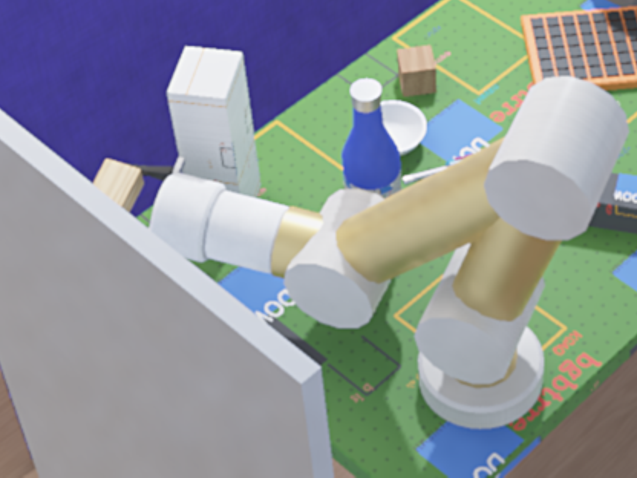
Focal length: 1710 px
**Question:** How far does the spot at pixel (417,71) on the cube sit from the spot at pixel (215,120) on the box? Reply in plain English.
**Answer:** About 0.32 m.

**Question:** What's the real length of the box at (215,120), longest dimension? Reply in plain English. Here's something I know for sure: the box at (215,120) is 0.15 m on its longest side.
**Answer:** 0.15 m, as you mentioned.

